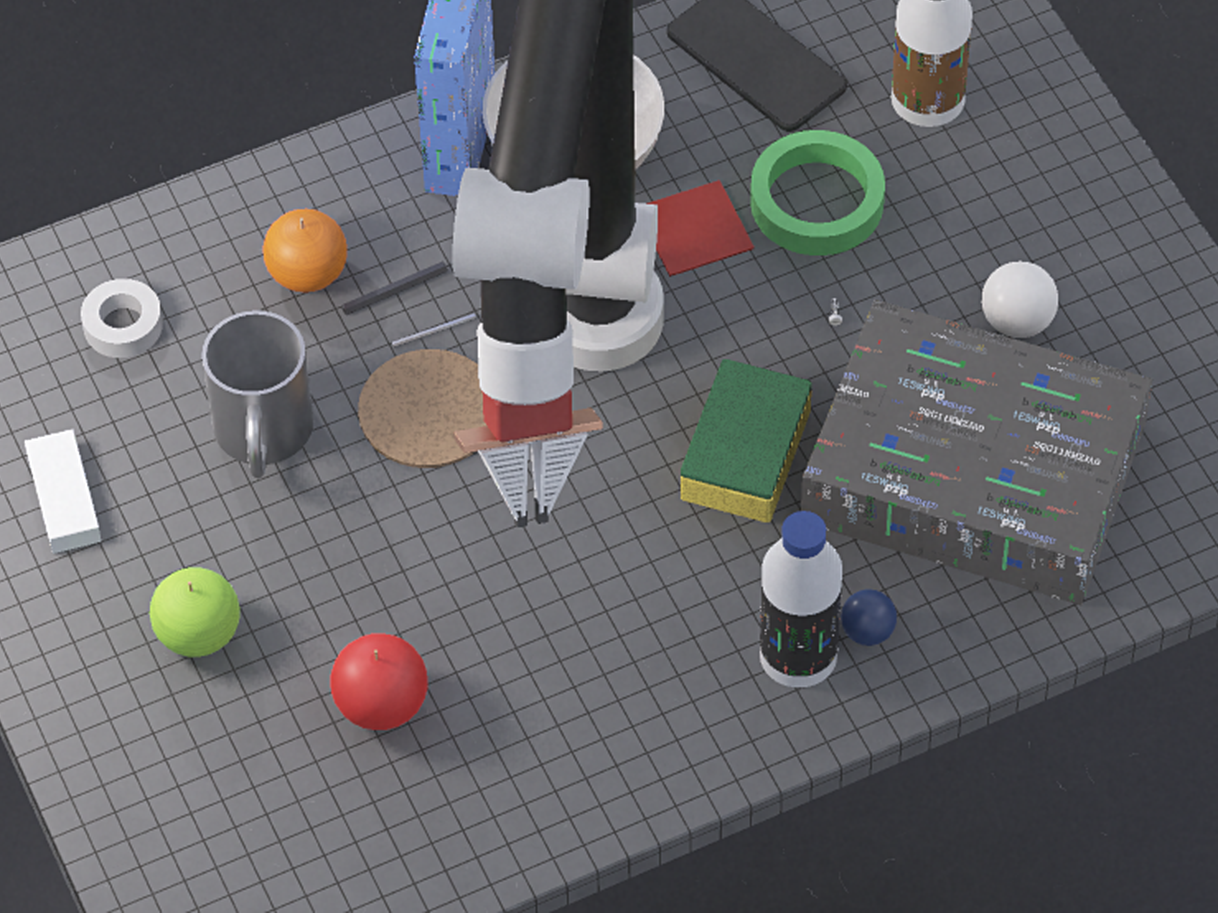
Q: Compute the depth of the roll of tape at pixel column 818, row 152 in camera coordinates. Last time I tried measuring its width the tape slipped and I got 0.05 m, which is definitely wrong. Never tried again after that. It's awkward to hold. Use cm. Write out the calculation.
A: Real span ≈ 10.0 cm
Endpoints: (752, 192), (884, 192)
Span in pixels = 884 − 752 = 132 px
Focal length ≈ 4300 px
Distance = focal length × real span ÷ span in pixels = 4300 × 10.0 ÷ 132 = 325.8 cm
